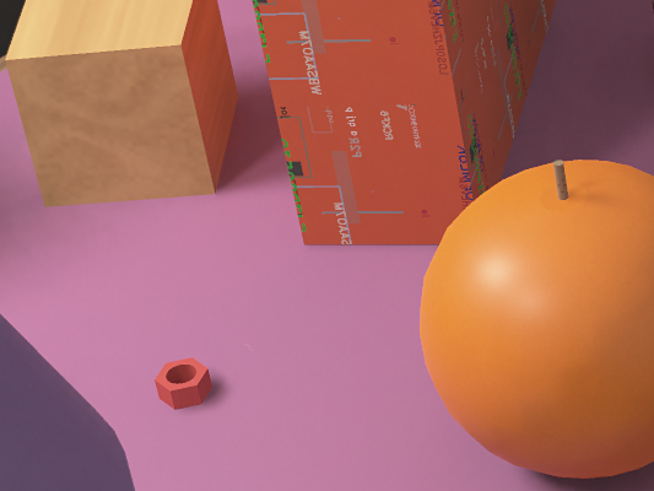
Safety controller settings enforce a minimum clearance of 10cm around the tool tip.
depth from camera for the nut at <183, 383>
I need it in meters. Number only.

0.848

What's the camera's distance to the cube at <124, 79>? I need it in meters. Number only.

0.912

